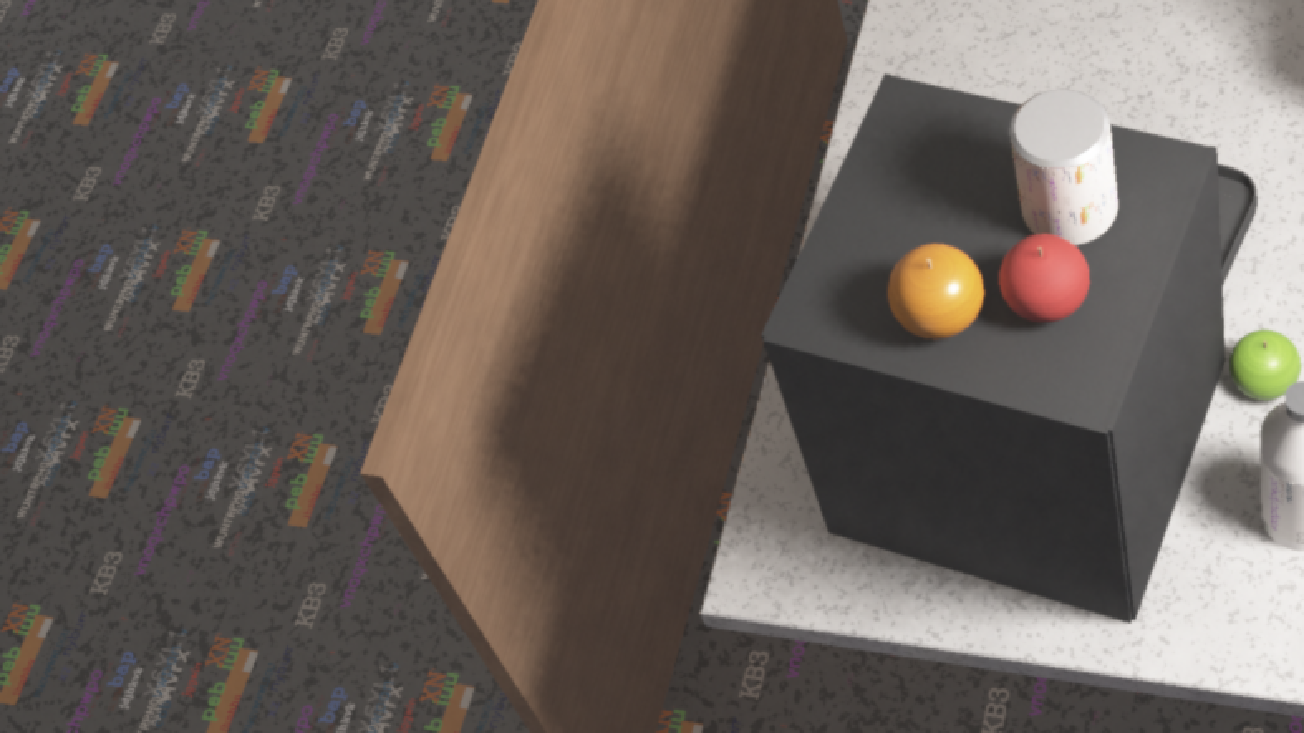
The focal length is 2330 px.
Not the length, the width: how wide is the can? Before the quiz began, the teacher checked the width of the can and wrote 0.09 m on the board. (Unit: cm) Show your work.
Actual size ≈ 9.0 cm, as given
Answer: 9.0 cm
